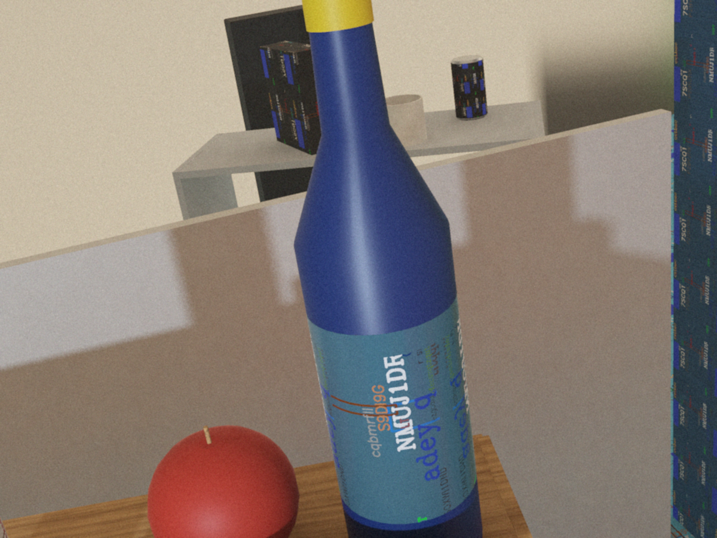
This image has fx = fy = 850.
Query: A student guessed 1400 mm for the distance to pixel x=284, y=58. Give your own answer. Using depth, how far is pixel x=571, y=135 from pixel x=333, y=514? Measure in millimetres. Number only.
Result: 644
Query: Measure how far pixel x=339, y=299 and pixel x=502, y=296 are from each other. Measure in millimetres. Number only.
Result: 695
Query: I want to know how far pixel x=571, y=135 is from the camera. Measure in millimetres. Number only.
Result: 1009
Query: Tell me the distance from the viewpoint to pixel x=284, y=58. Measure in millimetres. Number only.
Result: 1646
